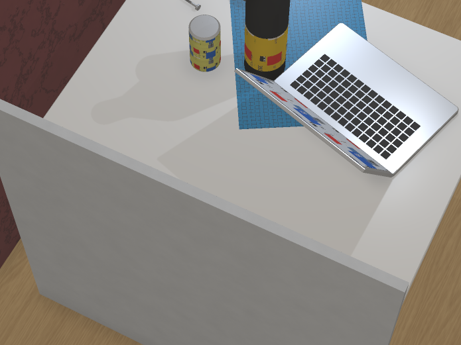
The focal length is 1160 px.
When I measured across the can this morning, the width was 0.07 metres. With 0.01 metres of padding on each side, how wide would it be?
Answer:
0.09 metres
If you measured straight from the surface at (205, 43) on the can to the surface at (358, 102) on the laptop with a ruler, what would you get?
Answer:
0.37 metres
